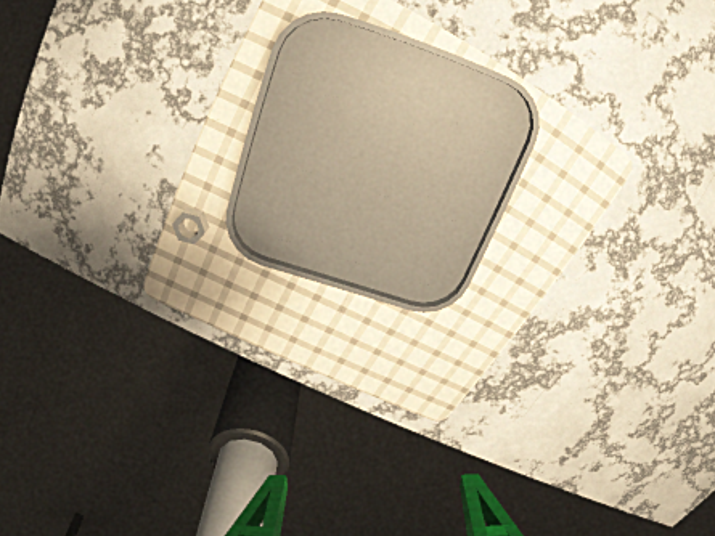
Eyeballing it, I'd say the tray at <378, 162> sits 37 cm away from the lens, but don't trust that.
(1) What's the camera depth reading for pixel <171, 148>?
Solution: 39.1 cm.
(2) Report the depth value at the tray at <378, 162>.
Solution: 39.4 cm.
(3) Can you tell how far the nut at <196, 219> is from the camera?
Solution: 40.3 cm.
